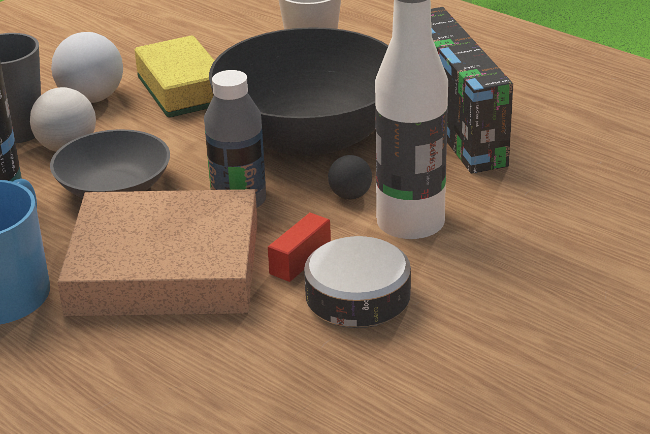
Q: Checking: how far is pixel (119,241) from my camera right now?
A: roughly 1094 mm
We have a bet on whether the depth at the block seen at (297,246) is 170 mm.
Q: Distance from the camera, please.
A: roughly 1092 mm
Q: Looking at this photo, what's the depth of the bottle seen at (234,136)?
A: roughly 1146 mm
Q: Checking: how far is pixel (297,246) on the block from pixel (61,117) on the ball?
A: roughly 296 mm
